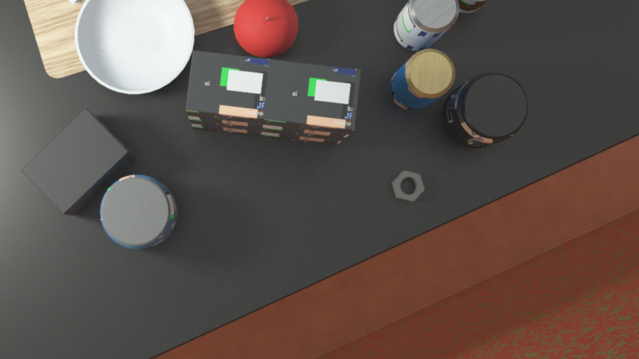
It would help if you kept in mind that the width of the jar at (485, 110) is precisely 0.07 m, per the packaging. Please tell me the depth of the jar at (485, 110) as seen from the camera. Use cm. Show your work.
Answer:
True size ≈ 7.0 cm (from the question)
Opposite edges: (473, 77), (496, 143)
Size in pixels = √((496 - 473)² + (143 - 77)²) = 70 px
Focal length ≈ 1160 px
Depth = focal length × true size / size in pixels = 1160 × 7.0 / 70 = 116.0 cm
